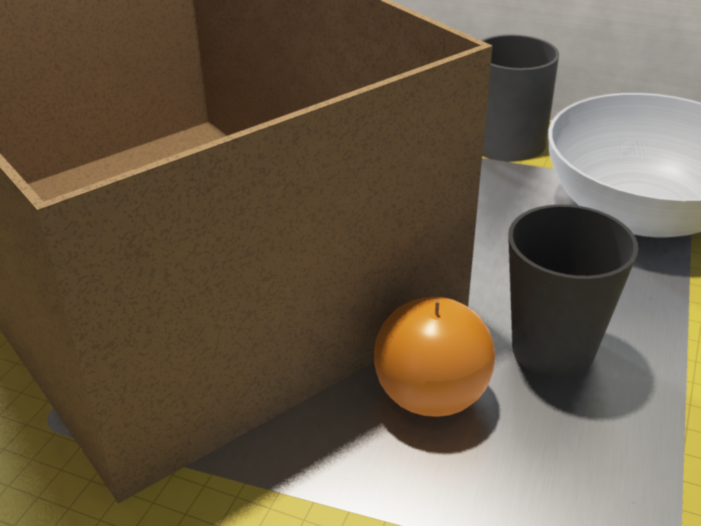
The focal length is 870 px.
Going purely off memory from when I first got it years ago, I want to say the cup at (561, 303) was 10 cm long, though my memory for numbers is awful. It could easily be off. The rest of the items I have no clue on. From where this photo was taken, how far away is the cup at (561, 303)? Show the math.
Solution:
Actual size ≈ 12.2 cm
Opposite edges: (522, 365), (587, 208)
Size in the image = sqrt((587 - 522)^2 + (365 - 208)^2) = 170 px
Distance from the camera = focal length * actual size / size in the image = 870 * 12.2 / 170 = 62.4 cm
